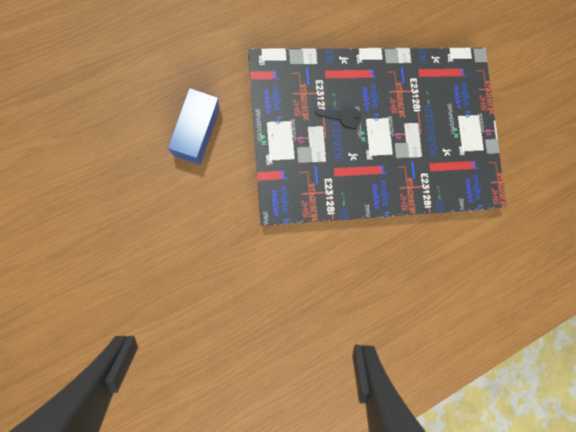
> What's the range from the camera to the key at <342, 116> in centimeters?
Approx. 32.4 centimetres.
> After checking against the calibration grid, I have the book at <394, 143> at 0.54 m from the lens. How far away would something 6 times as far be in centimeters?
324 centimetres.
